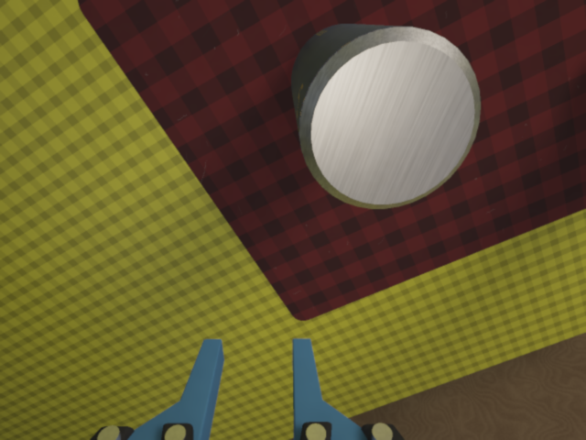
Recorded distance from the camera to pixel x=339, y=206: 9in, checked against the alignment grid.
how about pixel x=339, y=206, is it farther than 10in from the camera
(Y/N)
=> N
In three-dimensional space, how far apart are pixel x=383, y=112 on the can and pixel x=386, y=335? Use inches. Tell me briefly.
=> 9in
